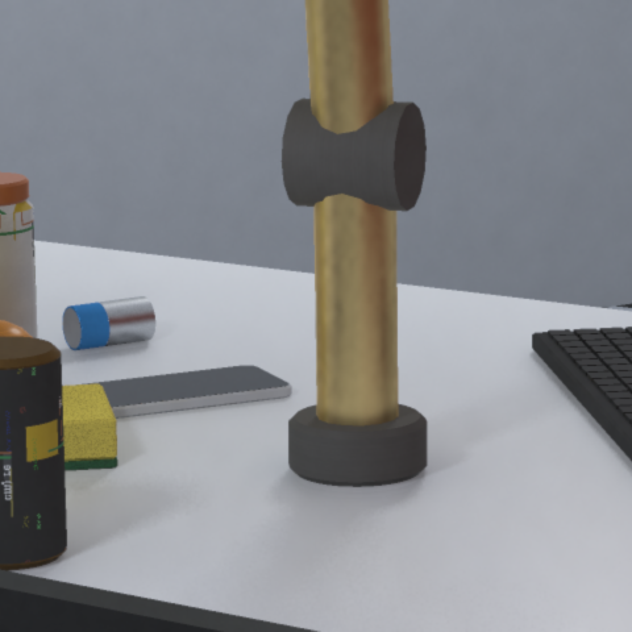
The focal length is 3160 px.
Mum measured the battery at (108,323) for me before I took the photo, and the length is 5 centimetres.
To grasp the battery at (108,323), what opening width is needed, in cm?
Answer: 2
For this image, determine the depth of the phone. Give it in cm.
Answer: 161
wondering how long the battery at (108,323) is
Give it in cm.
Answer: 5
